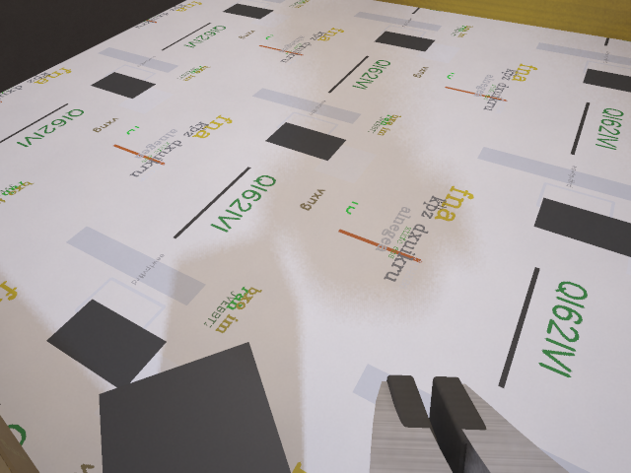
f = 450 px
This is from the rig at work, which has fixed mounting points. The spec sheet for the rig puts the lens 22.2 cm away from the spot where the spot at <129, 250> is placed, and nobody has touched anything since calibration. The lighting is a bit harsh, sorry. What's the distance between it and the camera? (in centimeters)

22.2 centimeters

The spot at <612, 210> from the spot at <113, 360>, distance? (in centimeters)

24.8 centimeters

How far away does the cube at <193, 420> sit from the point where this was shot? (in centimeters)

11.9 centimeters

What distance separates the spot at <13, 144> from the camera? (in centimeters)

29.1 centimeters

